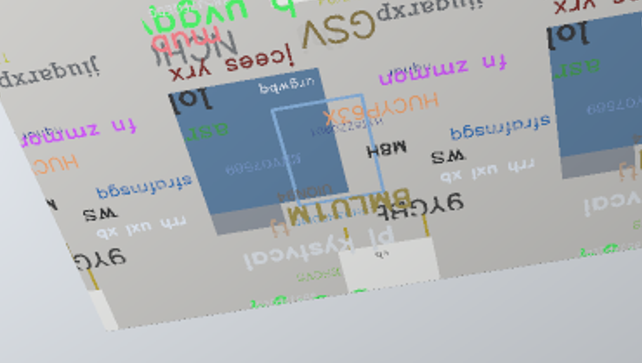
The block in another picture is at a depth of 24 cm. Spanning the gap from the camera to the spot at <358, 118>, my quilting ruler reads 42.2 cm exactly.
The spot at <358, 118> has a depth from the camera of 42.2 cm.
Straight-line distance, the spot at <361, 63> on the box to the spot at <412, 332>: 19.5 cm.
